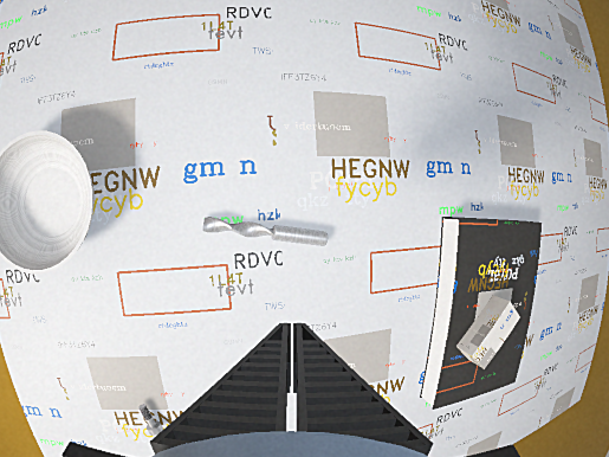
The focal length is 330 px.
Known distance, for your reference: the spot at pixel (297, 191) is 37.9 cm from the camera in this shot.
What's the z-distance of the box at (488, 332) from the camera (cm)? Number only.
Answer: 37.9
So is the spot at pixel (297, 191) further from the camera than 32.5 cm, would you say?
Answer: yes
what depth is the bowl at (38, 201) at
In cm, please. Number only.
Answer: 29.8
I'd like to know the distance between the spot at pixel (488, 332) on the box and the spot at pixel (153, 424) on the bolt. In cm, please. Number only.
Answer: 45.6
